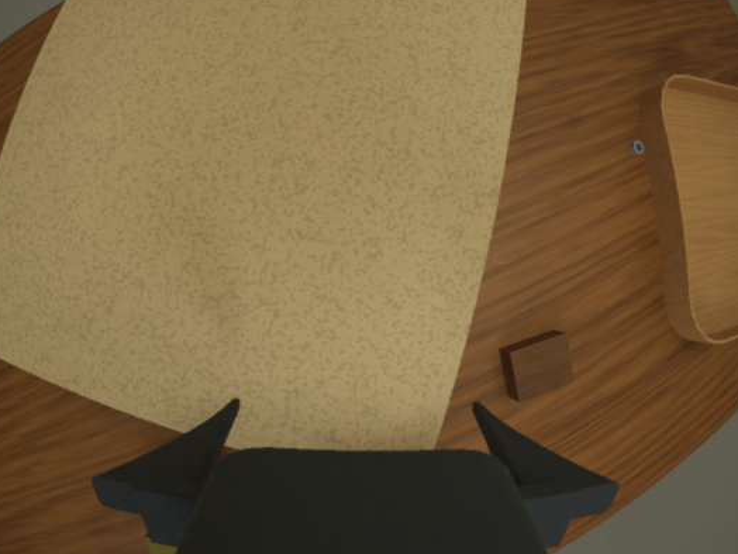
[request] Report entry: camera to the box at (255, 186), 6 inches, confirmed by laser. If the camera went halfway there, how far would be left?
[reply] 3 inches.
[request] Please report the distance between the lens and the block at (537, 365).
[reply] 8 inches.
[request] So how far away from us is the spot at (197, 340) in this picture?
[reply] 6 inches.
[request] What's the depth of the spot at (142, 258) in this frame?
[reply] 6 inches.
